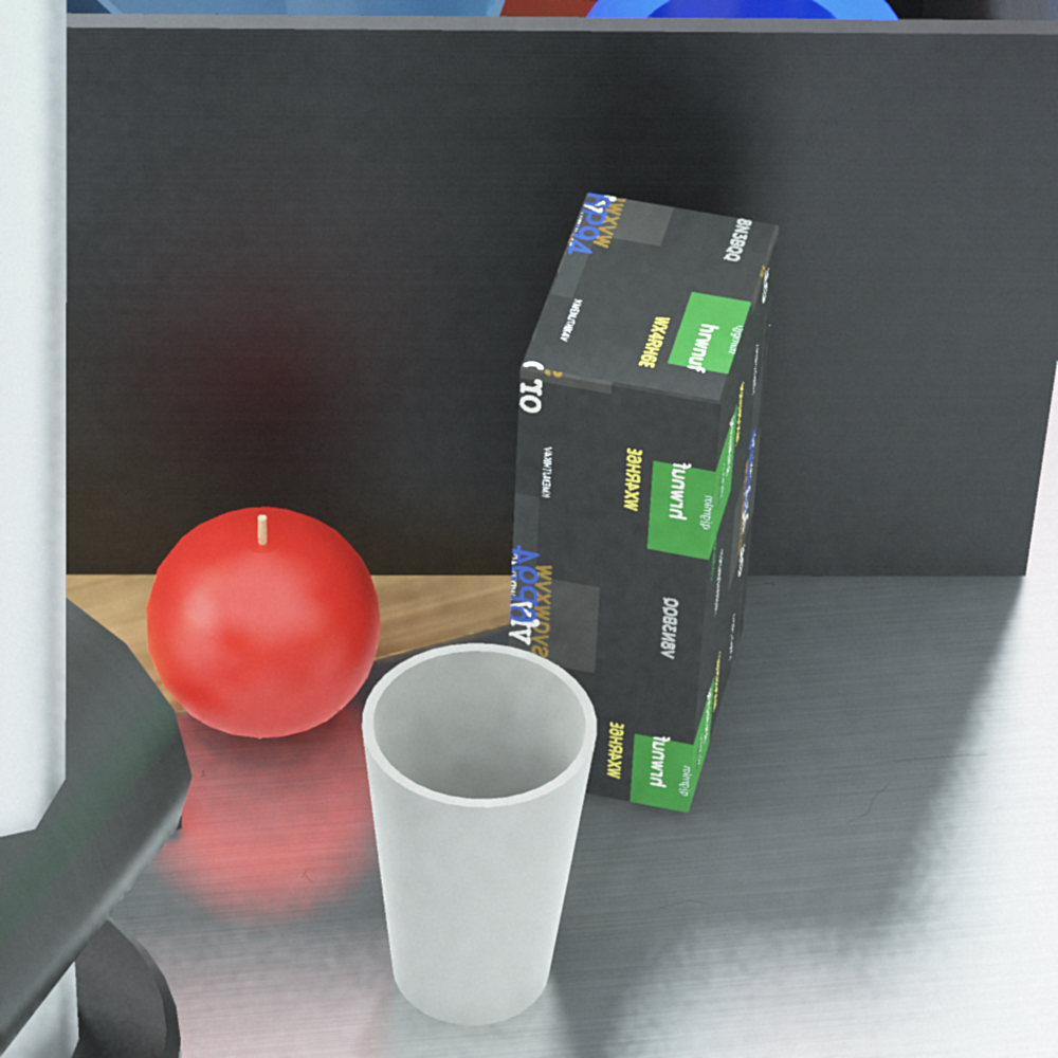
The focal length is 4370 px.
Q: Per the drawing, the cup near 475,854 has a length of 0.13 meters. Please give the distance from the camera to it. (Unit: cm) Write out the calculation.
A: Physical span = 13.0 cm, as given
Endpoints: (469, 644), (515, 1015)
Apparent span = sqrt((515 - 469)**2 + (1015 - 644)**2) = 374 px
Distance from the camera = focal length * physical span / apparent span = 4370 * 13.0 / 374 = 151.9 cm
